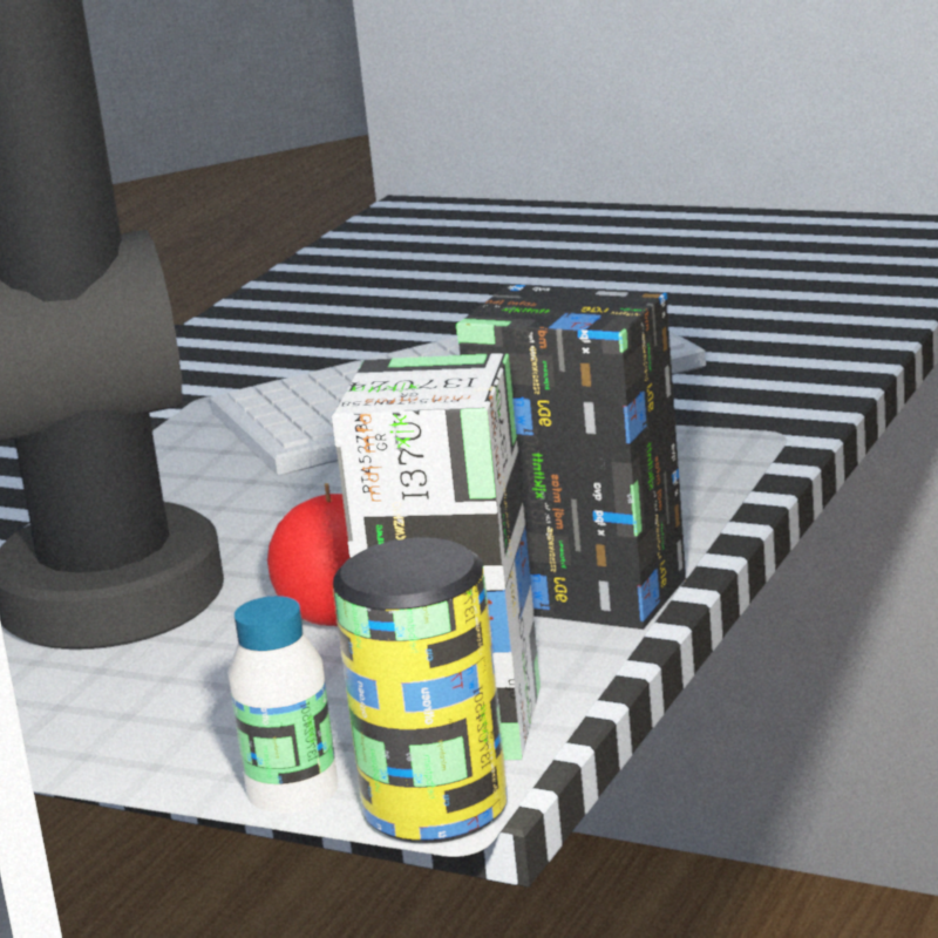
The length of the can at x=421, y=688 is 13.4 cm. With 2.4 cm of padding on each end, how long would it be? 18.2 cm.
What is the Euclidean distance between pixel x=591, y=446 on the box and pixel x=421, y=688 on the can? 21.9 cm.
